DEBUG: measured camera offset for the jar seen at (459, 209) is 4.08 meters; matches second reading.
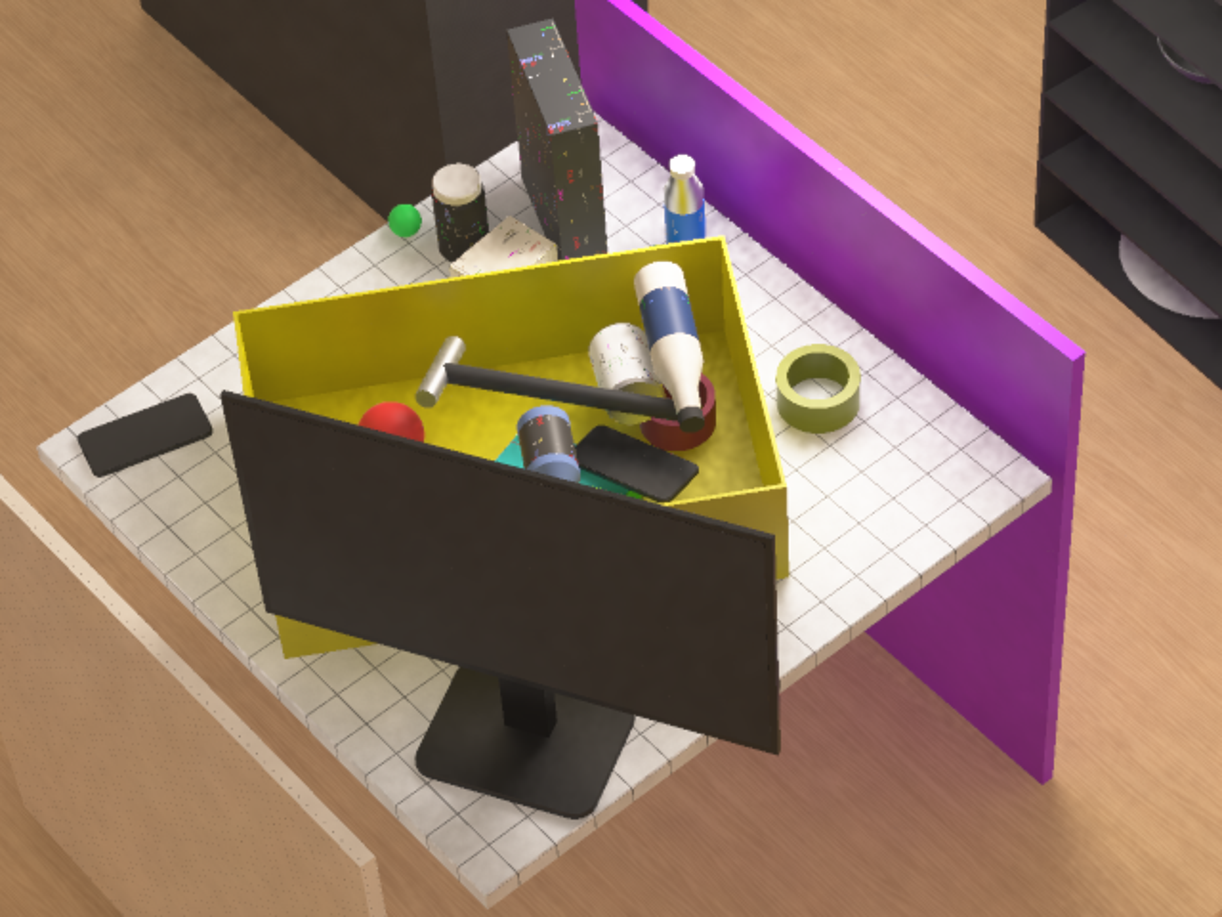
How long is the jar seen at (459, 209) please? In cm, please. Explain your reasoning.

Distance from the camera = 408.0 cm (as stated)
Opposite edges: (454, 164), (465, 251)
Size in the image = √((465 - 454)² + (251 - 164)²) = 88 px
Focal length ≈ 3550 px
True size = distance from the camera × size in the image / focal length = 408.0 × 88 / 3550 = 10.1 cm
